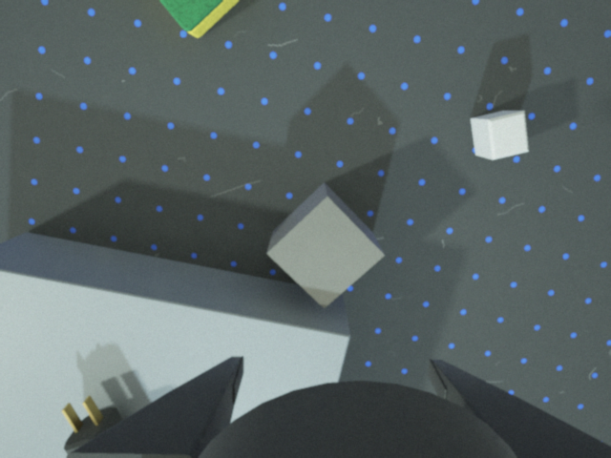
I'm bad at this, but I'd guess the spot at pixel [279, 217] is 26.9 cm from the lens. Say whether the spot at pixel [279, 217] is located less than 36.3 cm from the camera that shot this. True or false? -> True.
